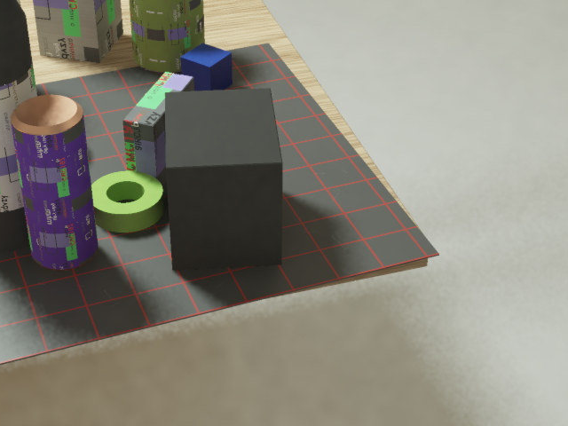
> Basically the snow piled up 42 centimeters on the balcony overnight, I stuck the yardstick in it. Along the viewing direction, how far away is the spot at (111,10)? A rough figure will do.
The distance from the camera to the spot at (111,10) is 117 centimeters.
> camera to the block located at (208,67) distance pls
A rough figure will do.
Relative to the camera, the block located at (208,67) sits at a depth of 109 centimeters.
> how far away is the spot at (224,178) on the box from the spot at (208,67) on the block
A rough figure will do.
Going straight from the spot at (208,67) on the block to the spot at (224,178) on the box covers 27 centimeters.
